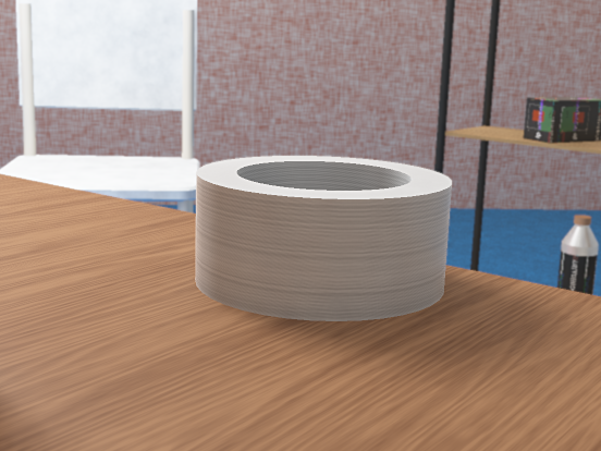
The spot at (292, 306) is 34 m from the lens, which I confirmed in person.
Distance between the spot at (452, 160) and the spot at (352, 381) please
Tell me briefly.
About 377.8 centimeters, straight-line.
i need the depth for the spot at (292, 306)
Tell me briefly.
I think there's been a mix-up: it looks like 33.8 centimeters, not 34 m.
